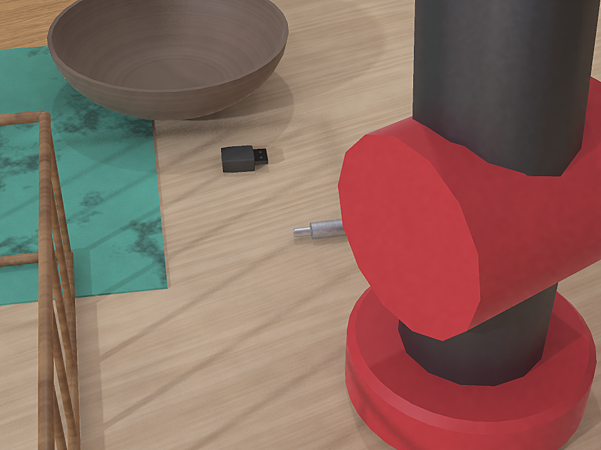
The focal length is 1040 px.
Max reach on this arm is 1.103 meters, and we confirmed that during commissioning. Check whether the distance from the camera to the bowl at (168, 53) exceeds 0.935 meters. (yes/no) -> No
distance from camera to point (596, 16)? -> 0.393 meters
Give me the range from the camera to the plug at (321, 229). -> 0.617 meters
